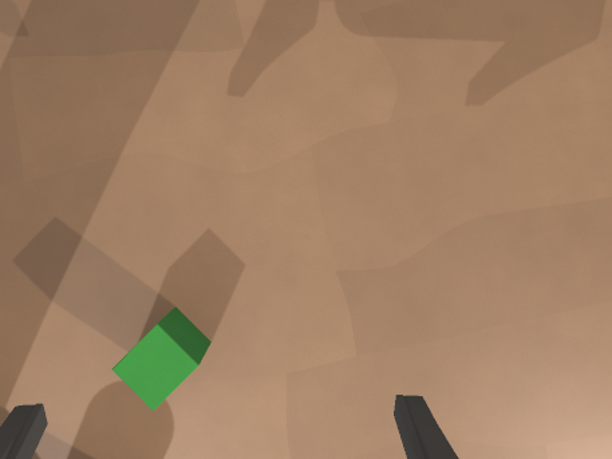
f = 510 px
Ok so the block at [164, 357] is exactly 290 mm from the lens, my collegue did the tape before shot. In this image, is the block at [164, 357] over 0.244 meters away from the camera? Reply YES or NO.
YES.

